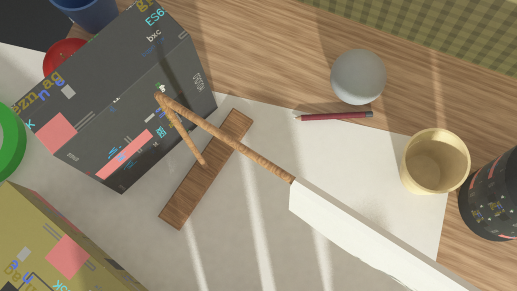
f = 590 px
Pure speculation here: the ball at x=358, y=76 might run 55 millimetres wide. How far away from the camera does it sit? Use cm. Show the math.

Physical size ≈ 6.4 cm
Opposite edges: (333, 89), (383, 64)
Size in pixels = sqrt((383 - 333)^2 + (89 - 64)^2) = 56 px
Depth = focal length * physical size / size in pixels = 590 * 6.4 / 56 = 67.4 cm
